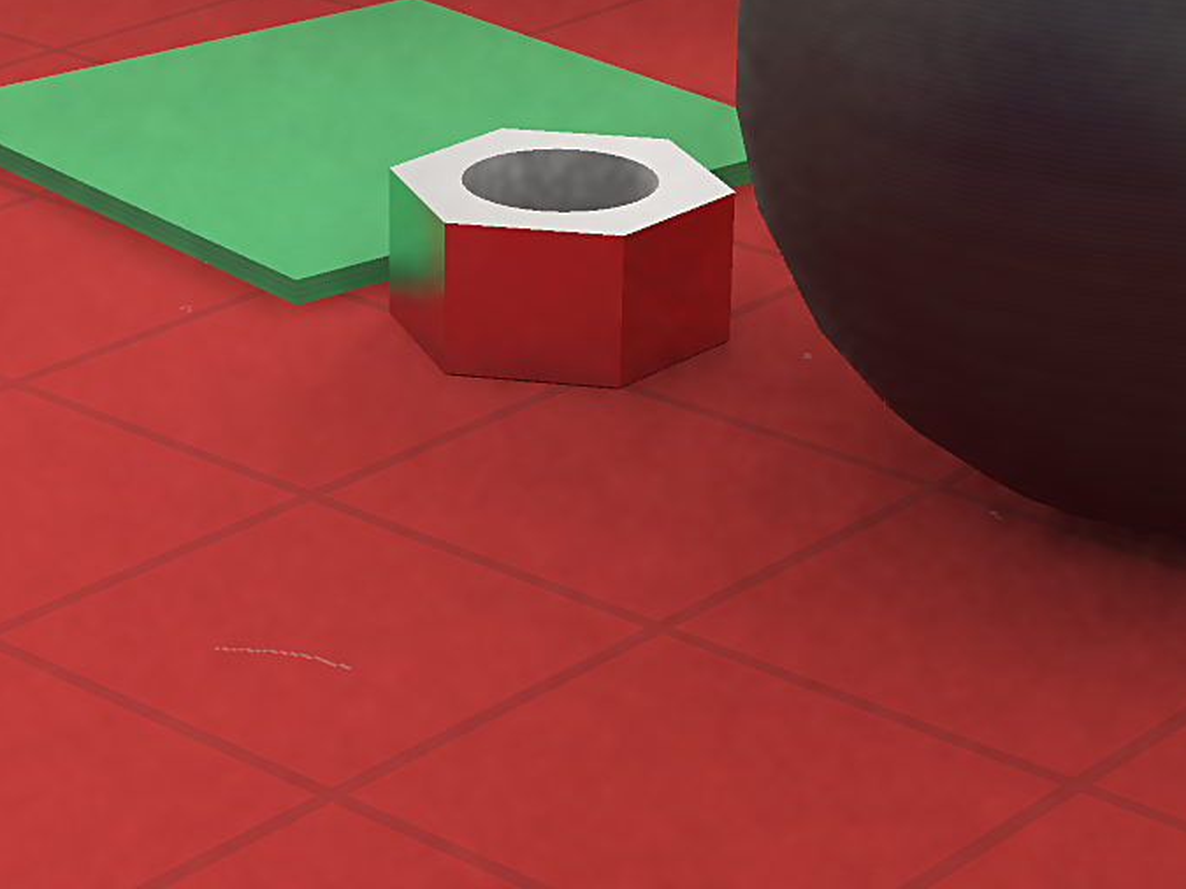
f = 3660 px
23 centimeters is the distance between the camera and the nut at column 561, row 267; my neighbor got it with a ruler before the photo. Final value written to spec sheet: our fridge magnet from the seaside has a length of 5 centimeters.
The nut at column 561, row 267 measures 2 centimeters across.
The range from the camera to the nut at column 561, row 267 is 23 centimeters.
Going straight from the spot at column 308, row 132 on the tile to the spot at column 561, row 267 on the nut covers 5 centimeters.
